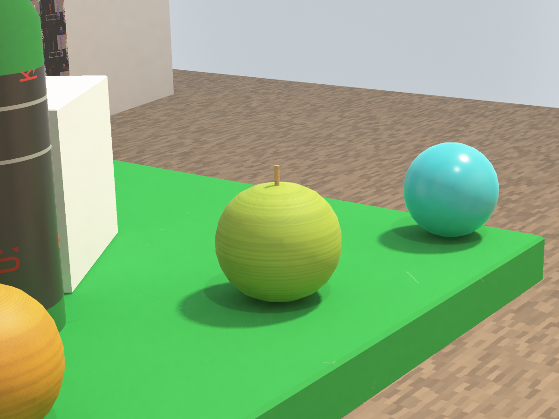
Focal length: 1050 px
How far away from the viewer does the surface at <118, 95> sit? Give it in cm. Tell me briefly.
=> Around 510.5cm.
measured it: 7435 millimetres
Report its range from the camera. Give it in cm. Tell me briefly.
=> The camera is 743.5cm from the surface at <118, 95>.
